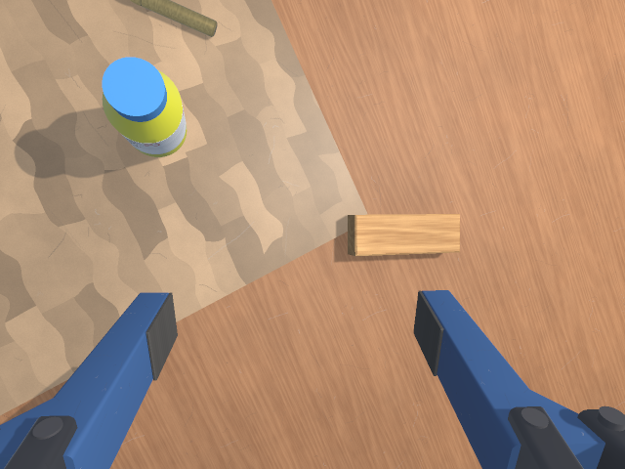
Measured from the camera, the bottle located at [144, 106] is 0.208 m away.
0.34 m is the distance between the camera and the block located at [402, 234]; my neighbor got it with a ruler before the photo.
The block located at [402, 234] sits 0.34 m from the camera.
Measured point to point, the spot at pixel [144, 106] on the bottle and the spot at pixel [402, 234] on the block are 0.22 m apart.
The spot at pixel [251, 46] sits 0.322 m from the camera.
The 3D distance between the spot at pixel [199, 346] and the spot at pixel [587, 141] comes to 0.429 m.
